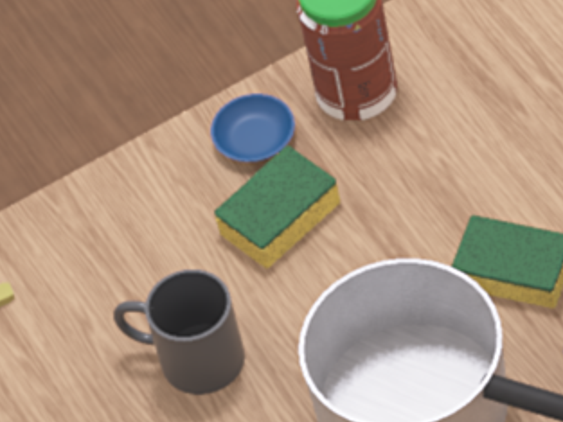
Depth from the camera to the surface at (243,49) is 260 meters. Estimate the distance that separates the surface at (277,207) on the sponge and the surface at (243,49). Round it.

That's roughly 1 meter.

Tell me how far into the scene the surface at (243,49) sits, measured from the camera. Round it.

I think there's been a mix-up: it looks like 4.2 meters, not 260 meters.

